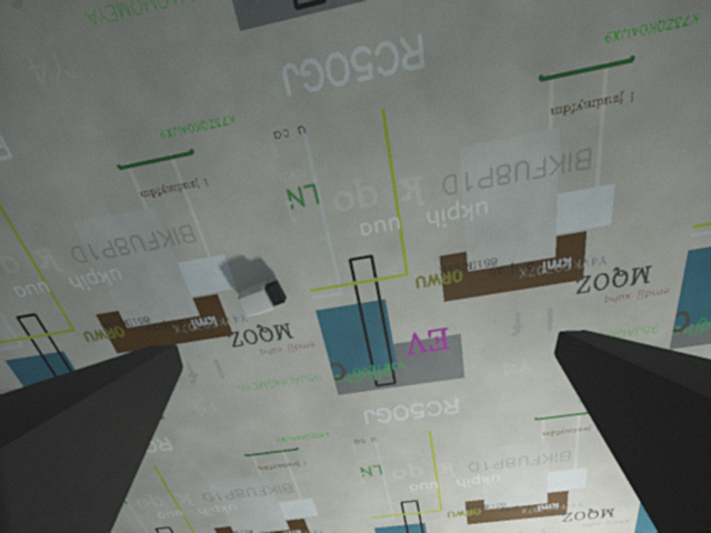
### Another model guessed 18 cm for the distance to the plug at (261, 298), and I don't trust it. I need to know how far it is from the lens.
approx. 20 cm

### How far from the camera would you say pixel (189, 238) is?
approx. 19.9 cm

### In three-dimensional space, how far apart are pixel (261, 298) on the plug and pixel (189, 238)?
approx. 5.6 cm

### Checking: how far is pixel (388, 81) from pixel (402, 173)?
approx. 4.6 cm

